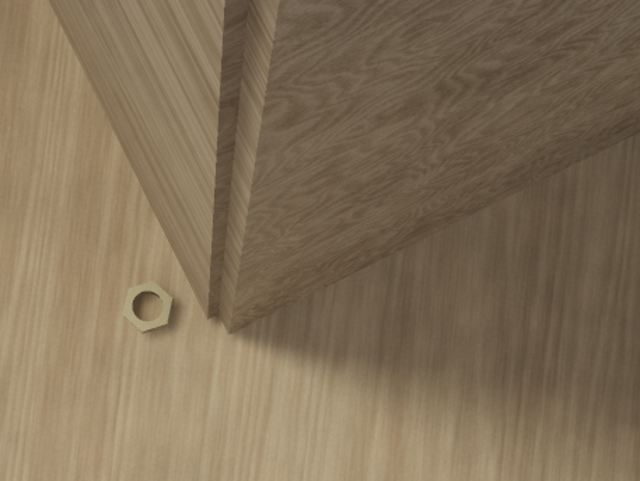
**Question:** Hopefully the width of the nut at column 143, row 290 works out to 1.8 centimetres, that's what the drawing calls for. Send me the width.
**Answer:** 1.4 centimetres

